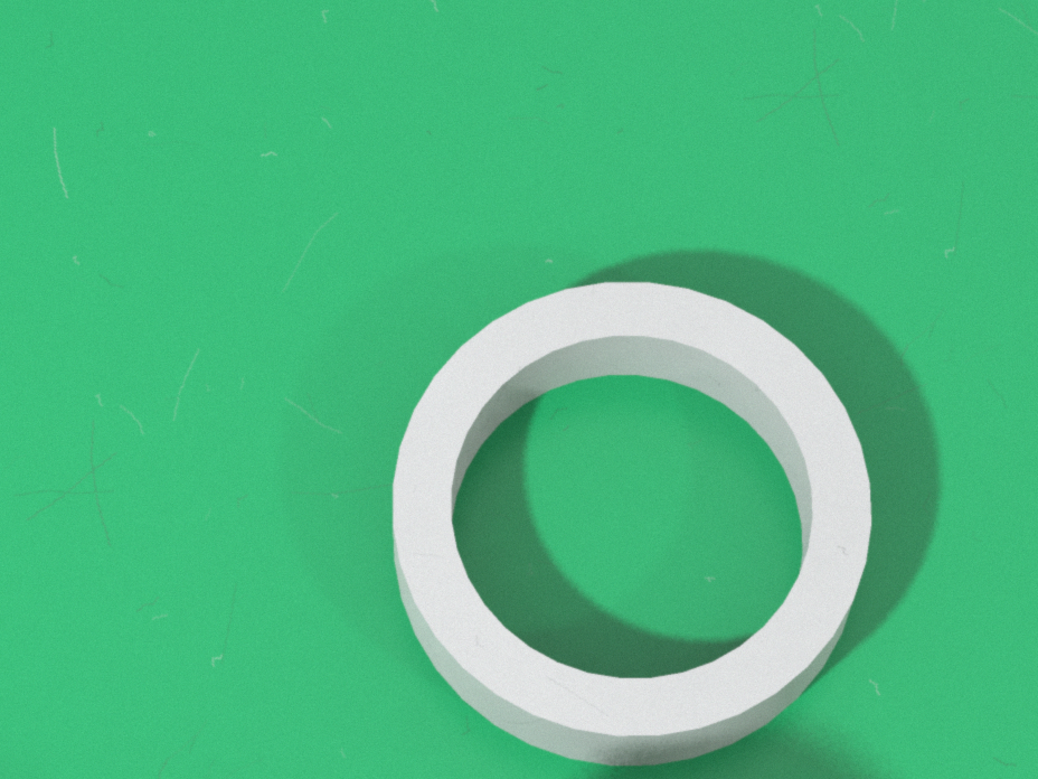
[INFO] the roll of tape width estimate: 10 centimetres
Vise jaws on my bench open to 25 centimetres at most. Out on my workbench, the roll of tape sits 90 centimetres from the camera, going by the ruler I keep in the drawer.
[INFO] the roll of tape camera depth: 90 centimetres
